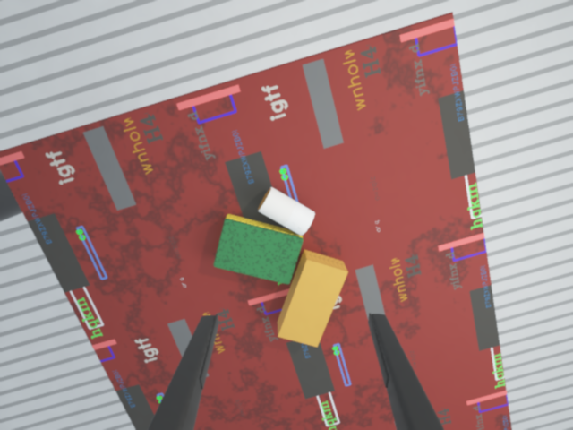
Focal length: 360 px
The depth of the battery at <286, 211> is 420 millimeters.
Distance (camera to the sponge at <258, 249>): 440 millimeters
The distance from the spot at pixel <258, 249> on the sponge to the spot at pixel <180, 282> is 120 millimeters.
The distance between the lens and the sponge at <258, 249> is 440 millimeters.
